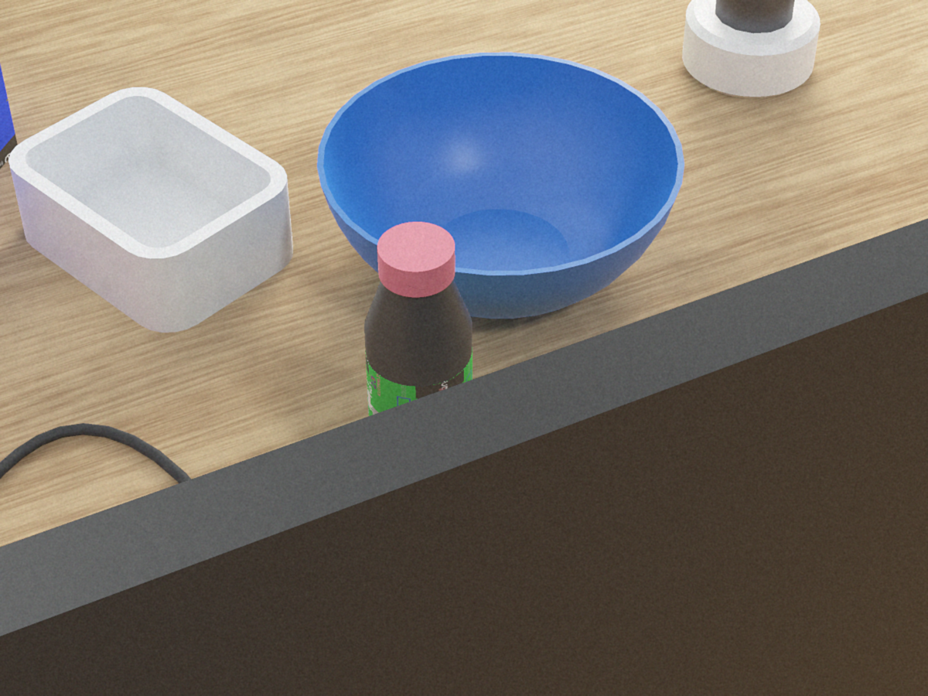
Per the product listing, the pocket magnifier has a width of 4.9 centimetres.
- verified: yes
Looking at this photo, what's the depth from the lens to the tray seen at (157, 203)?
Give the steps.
Real size ≈ 13.5 cm
Opposite edges: (48, 127), (261, 282)
Apparent size = √((261 - 48)² + (282 - 127)²) = 263 px
Focal length ≈ 1800 px
Depth = focal length · real size / apparent size = 1800 · 13.5 / 263 = 92.4 cm
